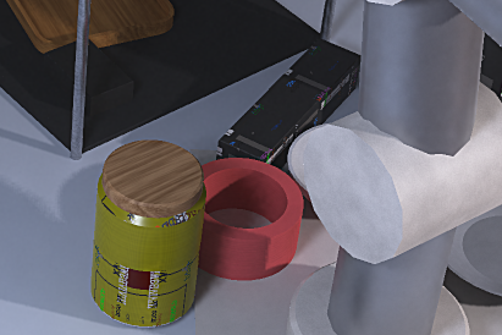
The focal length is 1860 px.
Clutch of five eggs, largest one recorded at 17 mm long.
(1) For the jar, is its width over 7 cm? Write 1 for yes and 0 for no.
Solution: 1
